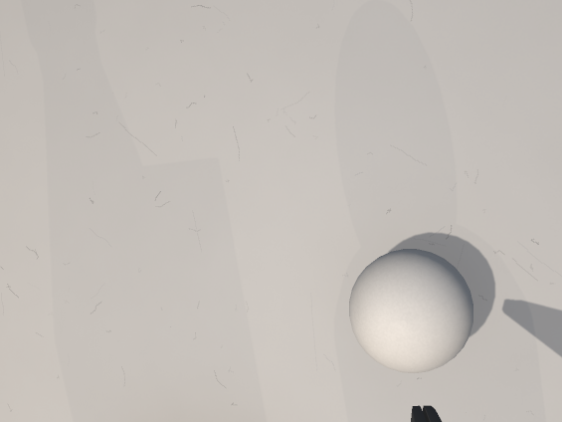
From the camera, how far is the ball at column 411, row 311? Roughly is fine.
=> 17 cm
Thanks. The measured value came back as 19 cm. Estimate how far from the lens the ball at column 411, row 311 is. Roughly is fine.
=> 19 cm
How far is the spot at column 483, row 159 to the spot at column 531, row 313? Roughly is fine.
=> 7 cm
